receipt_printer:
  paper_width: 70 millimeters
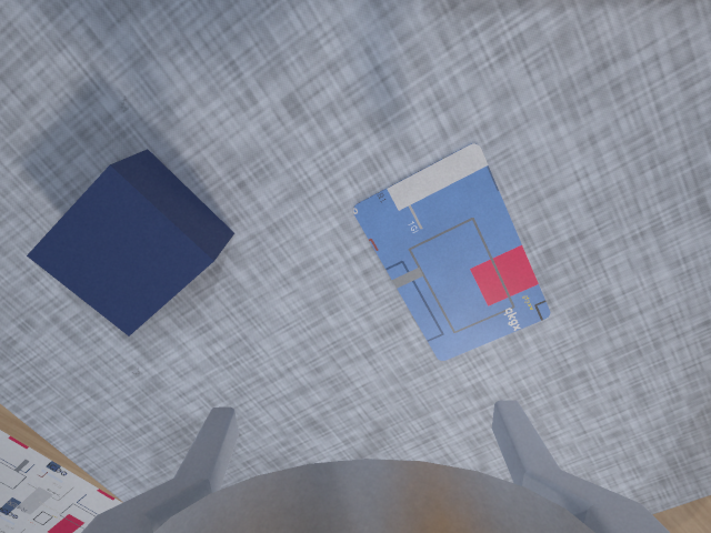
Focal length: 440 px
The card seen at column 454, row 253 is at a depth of 182 millimeters.
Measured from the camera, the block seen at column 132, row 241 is 153 millimeters away.
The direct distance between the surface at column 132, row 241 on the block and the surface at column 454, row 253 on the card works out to 122 millimeters.
